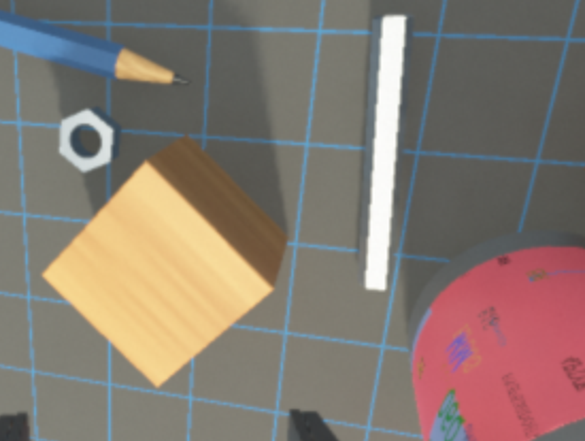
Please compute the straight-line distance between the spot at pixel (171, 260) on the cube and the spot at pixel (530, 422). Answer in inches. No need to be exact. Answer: approx. 3 in
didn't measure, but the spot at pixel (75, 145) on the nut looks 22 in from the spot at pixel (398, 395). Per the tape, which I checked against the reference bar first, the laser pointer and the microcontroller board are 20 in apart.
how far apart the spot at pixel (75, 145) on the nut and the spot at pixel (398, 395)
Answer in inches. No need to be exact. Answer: approx. 5 in
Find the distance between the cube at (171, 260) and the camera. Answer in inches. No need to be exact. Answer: approx. 6 in
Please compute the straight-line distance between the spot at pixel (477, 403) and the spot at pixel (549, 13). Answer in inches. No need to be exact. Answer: approx. 4 in
